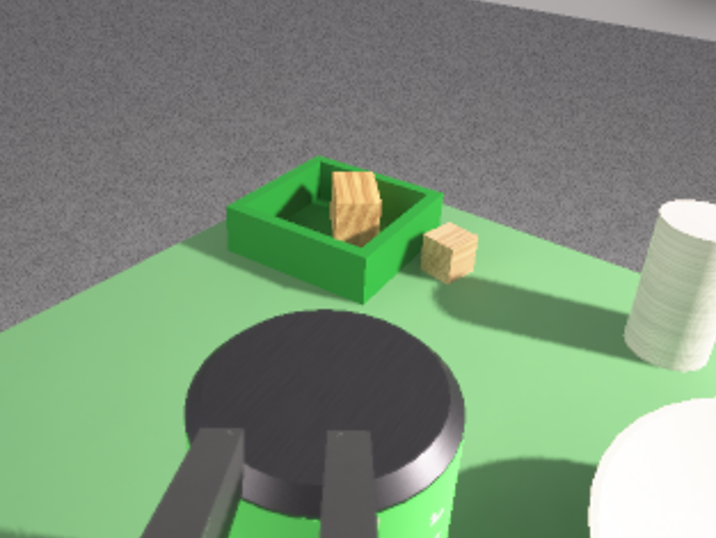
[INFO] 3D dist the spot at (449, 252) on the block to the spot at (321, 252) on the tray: 3 inches
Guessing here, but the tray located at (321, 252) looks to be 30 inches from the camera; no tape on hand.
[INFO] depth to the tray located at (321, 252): 16 inches
